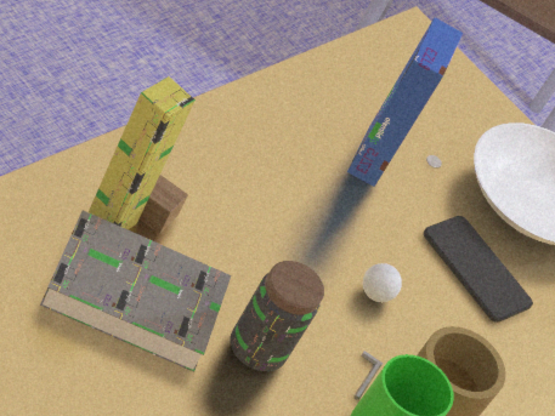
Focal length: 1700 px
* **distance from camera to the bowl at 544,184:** 2.1 m
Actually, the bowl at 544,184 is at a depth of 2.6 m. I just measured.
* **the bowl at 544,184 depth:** 2.6 m
